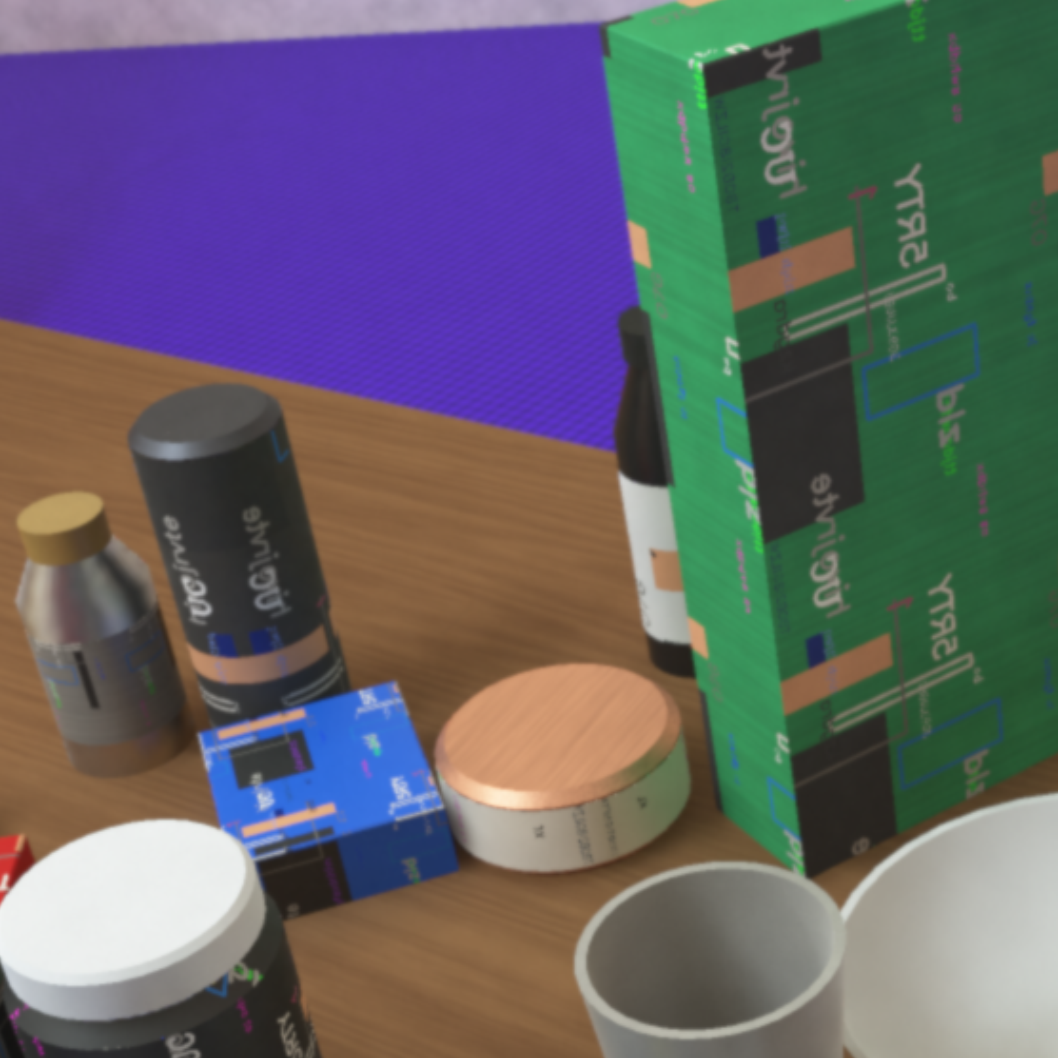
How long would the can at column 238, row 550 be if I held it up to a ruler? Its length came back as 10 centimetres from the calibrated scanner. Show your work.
Real size ≈ 10.0 cm (from the question)
Answer: 10.0 cm
